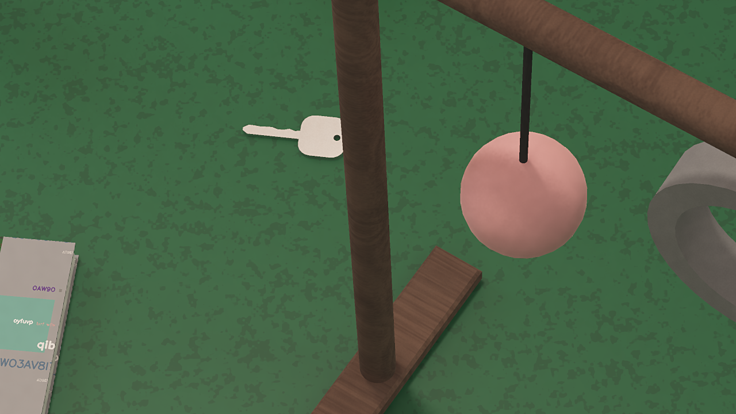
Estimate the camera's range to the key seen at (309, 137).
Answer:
The key seen at (309, 137) is at a depth of 141.6 centimetres.
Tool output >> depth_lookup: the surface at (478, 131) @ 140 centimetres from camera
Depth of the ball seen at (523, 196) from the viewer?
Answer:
The depth of the ball seen at (523, 196) is 103.9 centimetres.
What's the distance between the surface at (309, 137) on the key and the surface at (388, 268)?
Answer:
Measured in 3D, the distance from the surface at (309, 137) on the key to the surface at (388, 268) is 20.3 centimetres.
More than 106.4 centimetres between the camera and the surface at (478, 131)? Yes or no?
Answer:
yes
